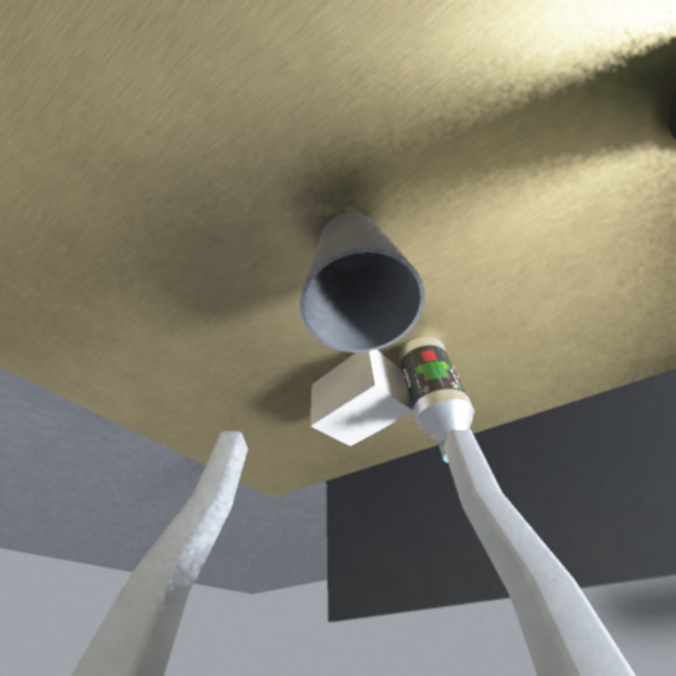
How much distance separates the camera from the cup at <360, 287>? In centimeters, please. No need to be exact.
28 centimetres.

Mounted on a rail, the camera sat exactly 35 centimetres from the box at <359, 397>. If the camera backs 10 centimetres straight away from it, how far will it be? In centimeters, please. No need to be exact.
45 centimetres.

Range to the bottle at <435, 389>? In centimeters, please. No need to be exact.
32 centimetres.

